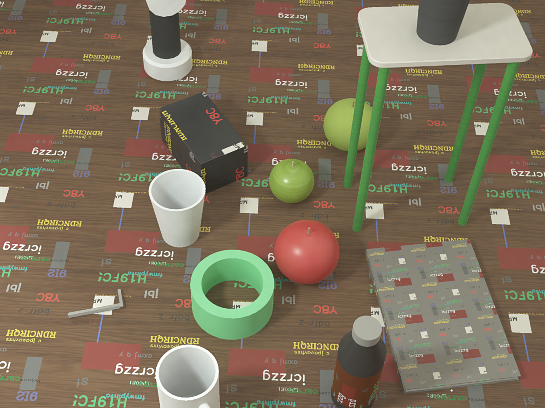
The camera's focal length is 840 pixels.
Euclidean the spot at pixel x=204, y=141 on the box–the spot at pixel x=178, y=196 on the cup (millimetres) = 92
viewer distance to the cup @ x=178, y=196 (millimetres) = 1117
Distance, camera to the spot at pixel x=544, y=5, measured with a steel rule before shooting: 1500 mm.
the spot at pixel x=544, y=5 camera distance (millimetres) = 1500
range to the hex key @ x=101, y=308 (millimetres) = 1045
